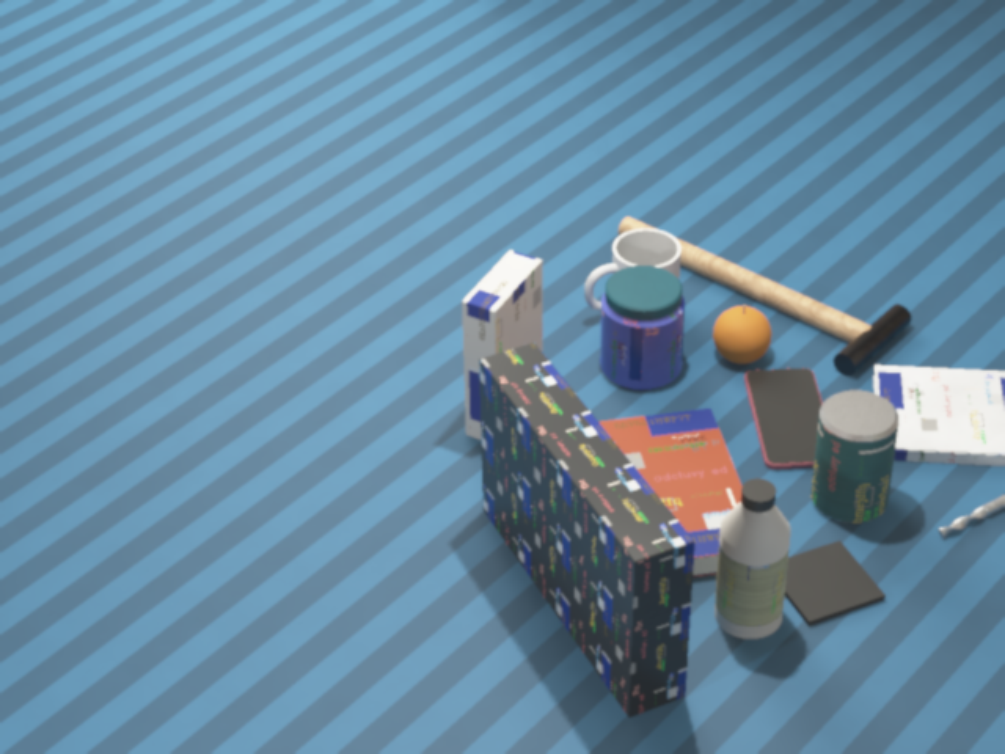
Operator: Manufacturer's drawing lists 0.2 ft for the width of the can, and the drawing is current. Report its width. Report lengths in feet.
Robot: 0.2 ft
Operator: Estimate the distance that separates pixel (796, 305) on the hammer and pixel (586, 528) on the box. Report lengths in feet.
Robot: 1.6 ft
